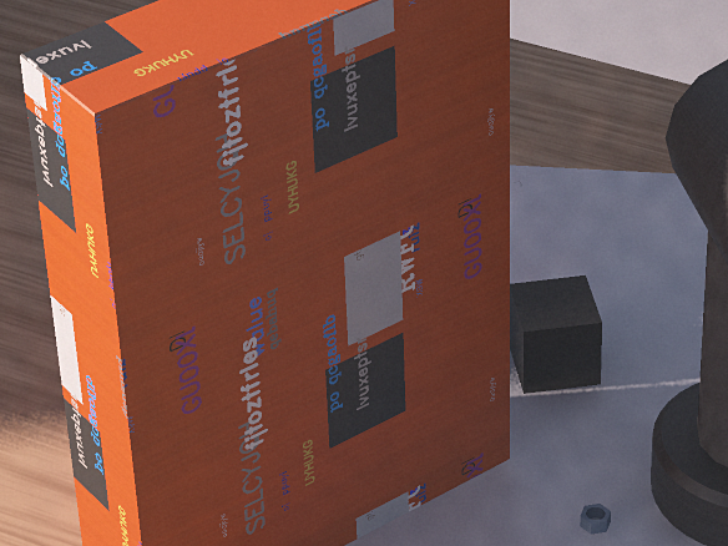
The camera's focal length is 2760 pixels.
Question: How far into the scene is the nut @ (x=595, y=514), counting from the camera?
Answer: 1283 mm

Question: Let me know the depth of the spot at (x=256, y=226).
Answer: 1138 mm

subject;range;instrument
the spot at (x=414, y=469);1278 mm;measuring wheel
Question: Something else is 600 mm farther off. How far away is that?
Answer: 1878 mm

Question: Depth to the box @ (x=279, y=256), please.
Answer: 1155 mm

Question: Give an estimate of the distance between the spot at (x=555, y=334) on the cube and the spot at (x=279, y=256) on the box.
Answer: 227 mm

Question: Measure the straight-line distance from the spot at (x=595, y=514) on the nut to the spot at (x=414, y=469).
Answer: 87 mm

